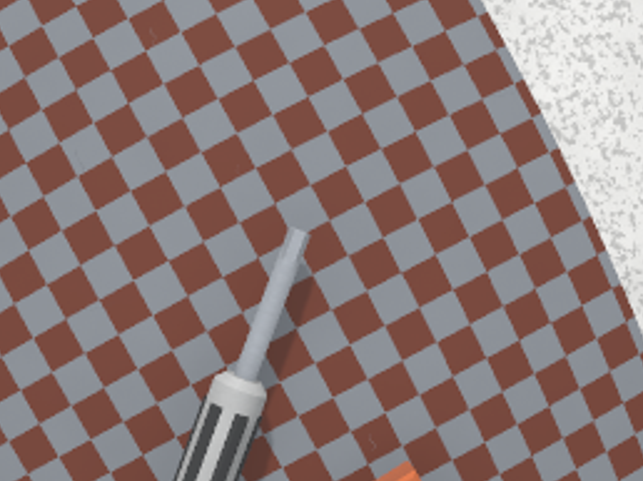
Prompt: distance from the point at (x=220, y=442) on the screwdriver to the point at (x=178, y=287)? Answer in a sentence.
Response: The direct distance between the point at (x=220, y=442) on the screwdriver and the point at (x=178, y=287) works out to 5.2 cm.

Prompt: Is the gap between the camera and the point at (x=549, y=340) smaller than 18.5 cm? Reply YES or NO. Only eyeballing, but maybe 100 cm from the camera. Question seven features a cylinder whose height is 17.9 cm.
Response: NO

